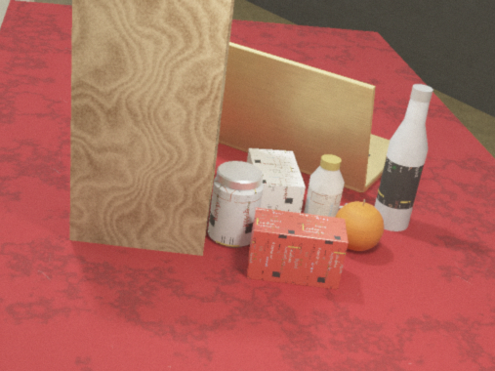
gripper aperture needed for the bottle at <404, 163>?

0.06 meters

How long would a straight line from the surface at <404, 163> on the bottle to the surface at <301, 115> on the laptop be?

0.21 meters

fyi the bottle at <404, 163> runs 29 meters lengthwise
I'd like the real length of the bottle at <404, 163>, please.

It looks closer to 0.24 meters, so I'd double-check that 29 meters.

